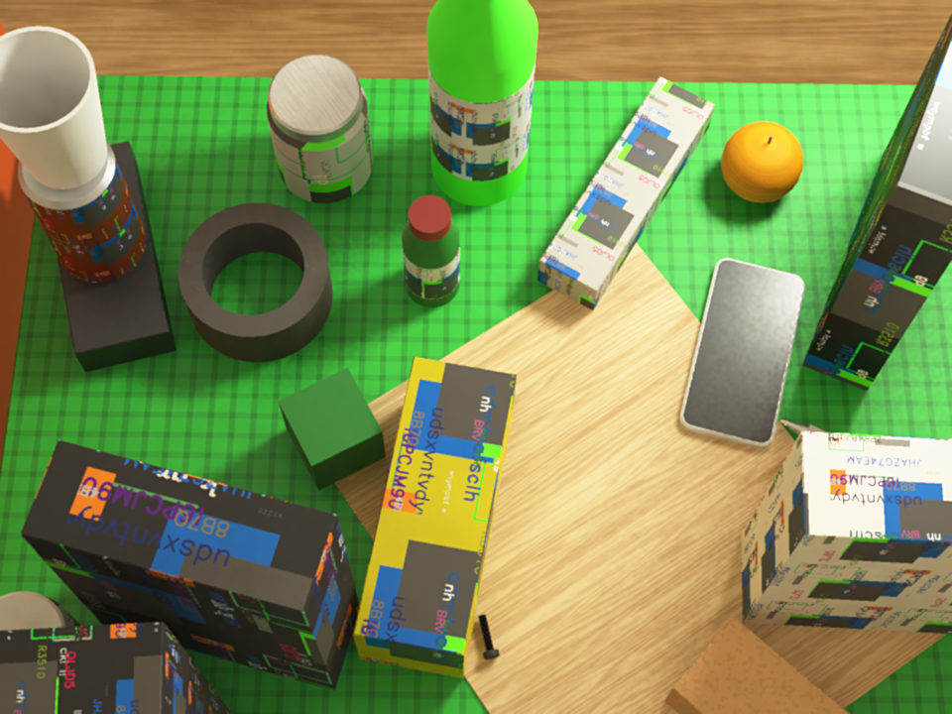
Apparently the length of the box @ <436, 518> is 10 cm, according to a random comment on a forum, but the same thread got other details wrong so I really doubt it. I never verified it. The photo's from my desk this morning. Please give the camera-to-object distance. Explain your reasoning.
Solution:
Real span ≈ 21.0 cm
Opposite edges: (406, 666), (463, 365)
Span in pixels = √((463 - 406)² + (666 - 365)²) = 306 px
Focal length ≈ 1560 px
Distance = focal length × real span / span in pixels = 1560 × 21.0 / 306 = 107.1 cm
